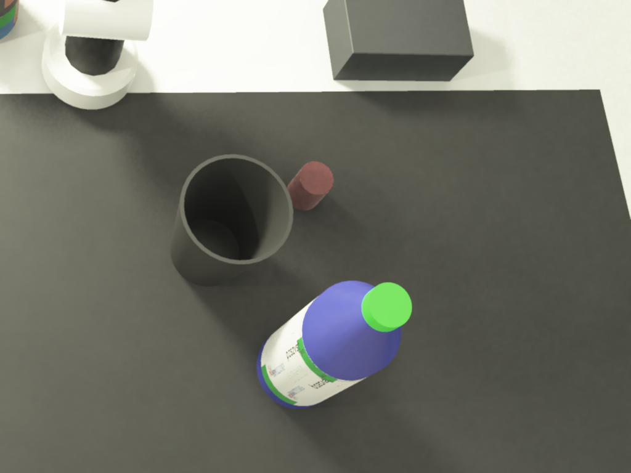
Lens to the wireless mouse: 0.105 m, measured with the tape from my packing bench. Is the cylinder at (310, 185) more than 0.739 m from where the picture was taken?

yes

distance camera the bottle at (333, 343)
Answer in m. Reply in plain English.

The camera is 0.736 m from the bottle at (333, 343).

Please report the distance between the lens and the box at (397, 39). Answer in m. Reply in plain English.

0.958 m.

